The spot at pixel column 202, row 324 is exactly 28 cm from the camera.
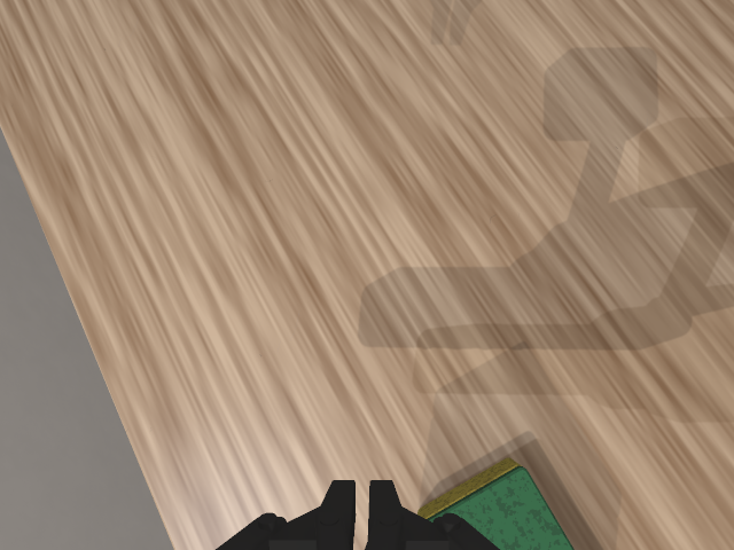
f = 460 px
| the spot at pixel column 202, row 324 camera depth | 28 cm |
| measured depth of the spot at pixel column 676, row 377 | 25.3 cm |
